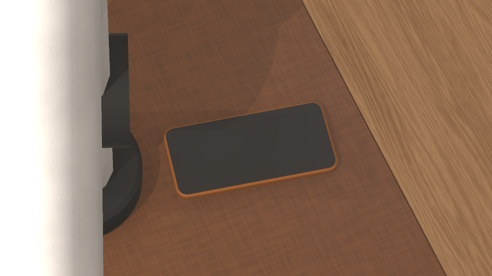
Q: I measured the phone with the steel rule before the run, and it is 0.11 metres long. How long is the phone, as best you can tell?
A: Using the given value, 0.11 metres.
